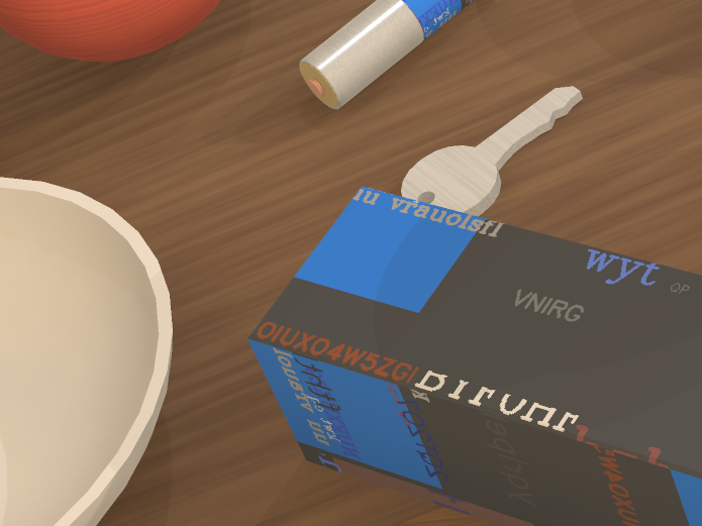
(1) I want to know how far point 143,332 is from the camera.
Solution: 599 mm
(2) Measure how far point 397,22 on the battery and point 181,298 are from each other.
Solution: 83 mm
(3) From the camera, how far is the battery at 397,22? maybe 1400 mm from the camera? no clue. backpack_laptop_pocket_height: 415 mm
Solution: 654 mm
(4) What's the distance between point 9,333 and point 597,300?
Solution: 155 mm
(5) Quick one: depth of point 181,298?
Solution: 630 mm
